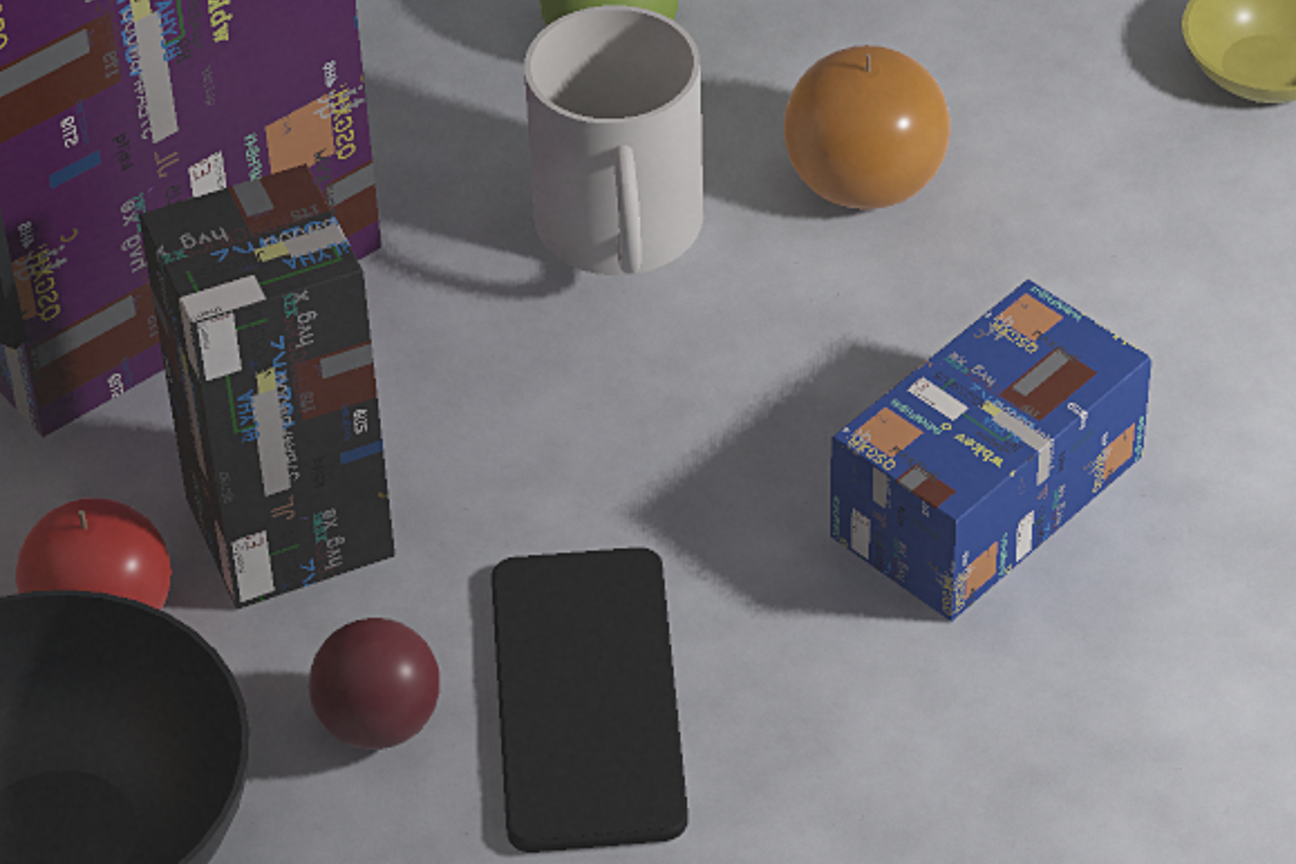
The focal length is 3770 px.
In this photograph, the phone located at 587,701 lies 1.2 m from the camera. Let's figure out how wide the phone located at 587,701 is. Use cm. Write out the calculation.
Distance: about 120.0 cm, as given
Edges: (500, 706), (674, 692)
Size in the image = sqrt((674 - 500)^2 + (706 - 692)^2) = 175 px
Real size = distance * size in the image / focal length = 120.0 * 175 / 3770 = 5.6 cm
